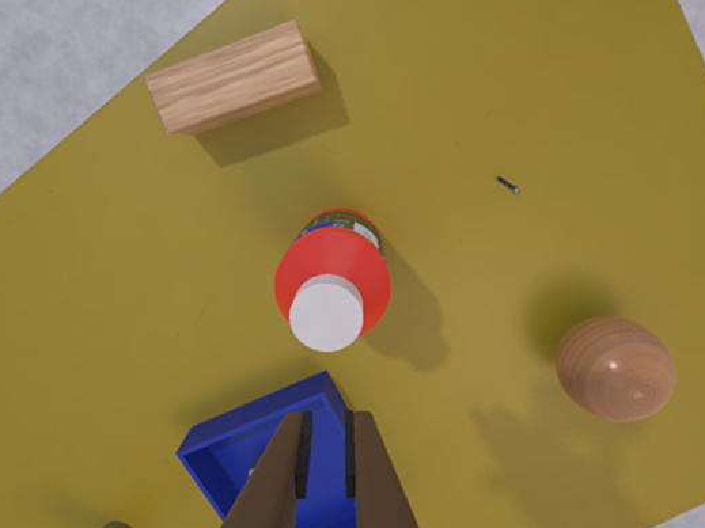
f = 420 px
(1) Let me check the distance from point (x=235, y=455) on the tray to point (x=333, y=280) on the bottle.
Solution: 0.233 m.
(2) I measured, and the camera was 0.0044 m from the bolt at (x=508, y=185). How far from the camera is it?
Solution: 0.0044 m can't be right. It looks like about 0.276 m.
